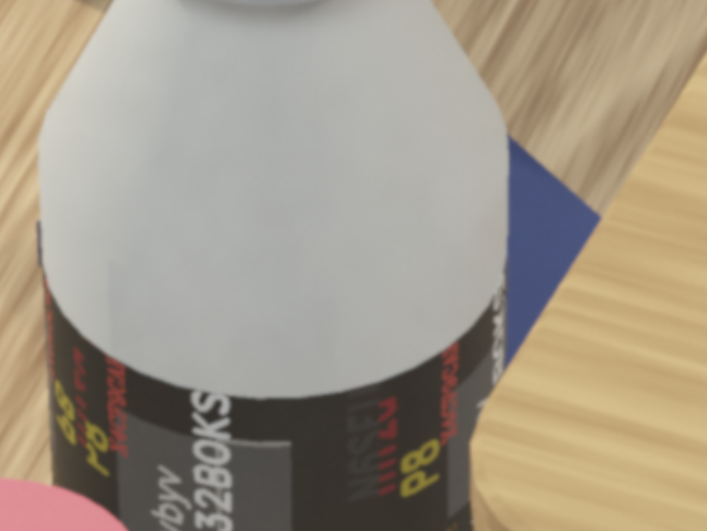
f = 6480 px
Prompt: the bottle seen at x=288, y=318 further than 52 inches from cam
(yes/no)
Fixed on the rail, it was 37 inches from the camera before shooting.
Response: no

